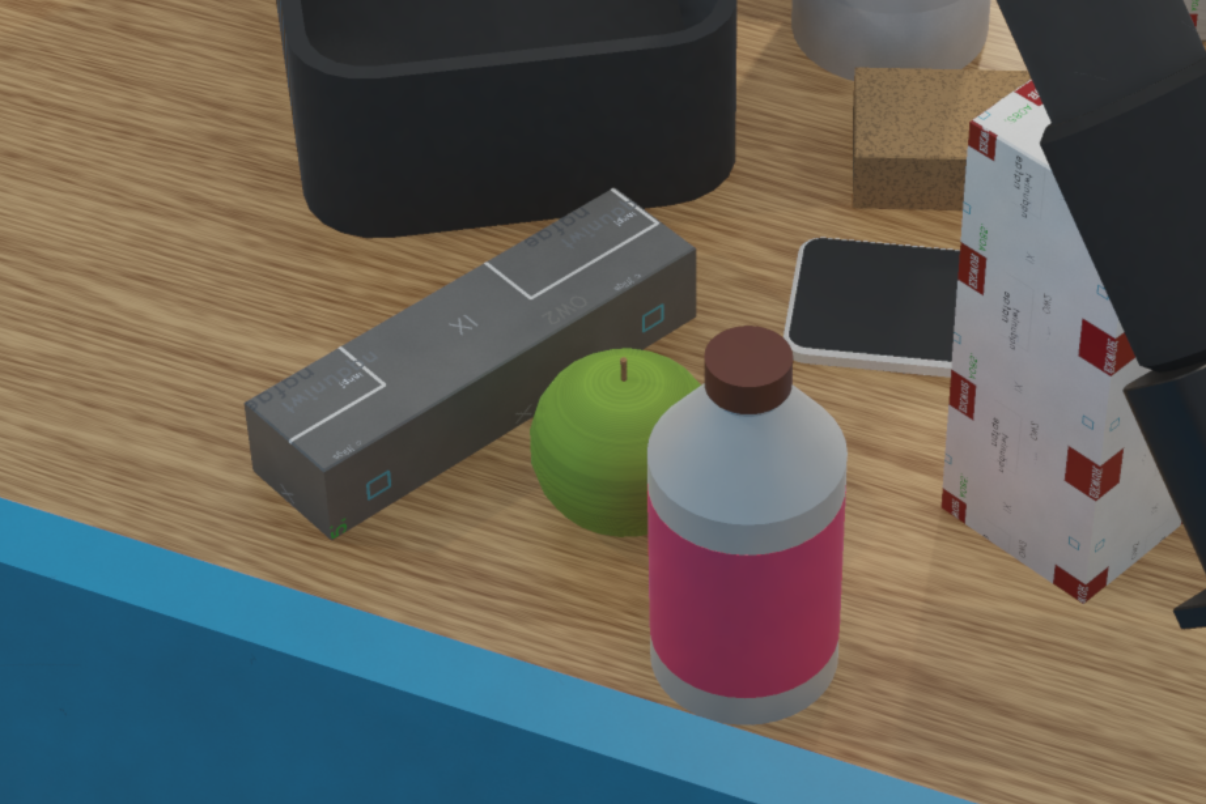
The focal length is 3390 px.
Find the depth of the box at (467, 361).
130.5 cm

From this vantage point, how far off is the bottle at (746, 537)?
115.7 cm

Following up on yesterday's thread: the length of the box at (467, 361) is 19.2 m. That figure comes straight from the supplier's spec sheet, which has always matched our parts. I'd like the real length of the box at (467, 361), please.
I think there's been a mix-up: it looks like 19.2 cm, not 19.2 m.

